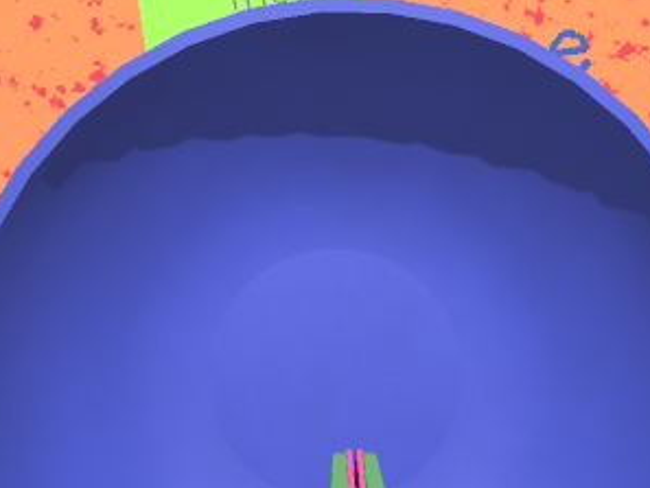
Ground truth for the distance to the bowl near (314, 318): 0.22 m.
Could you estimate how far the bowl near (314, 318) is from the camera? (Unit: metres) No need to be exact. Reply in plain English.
The depth is 0.22 m.
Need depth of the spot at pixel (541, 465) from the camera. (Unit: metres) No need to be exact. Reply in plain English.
The depth is 0.21 m.
